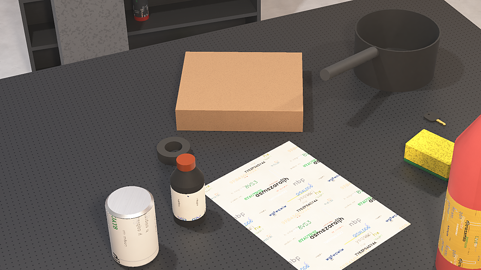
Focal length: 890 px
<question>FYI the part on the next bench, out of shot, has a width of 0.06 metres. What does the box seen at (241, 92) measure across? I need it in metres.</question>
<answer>0.24 metres</answer>
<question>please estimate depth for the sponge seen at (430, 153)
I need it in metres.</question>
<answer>1.53 metres</answer>
